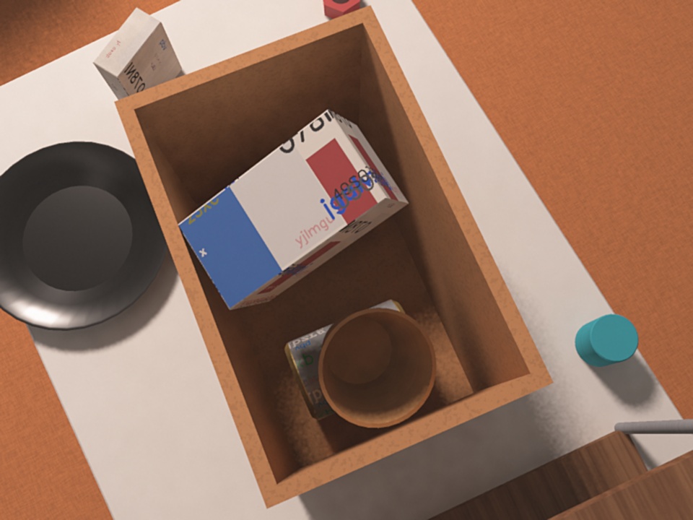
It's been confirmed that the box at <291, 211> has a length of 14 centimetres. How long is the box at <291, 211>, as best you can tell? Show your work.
Physical size ~ 14.0 cm (given)
There's nothing to calculate: the length is 14.0 cm.
